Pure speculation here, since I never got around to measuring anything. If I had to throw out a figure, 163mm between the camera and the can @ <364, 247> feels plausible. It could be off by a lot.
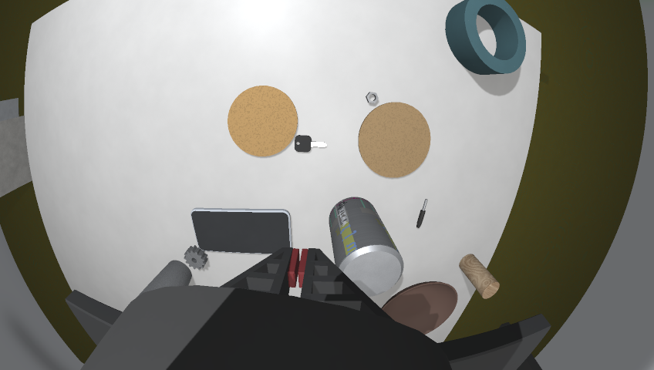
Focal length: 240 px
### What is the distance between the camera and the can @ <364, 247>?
210mm

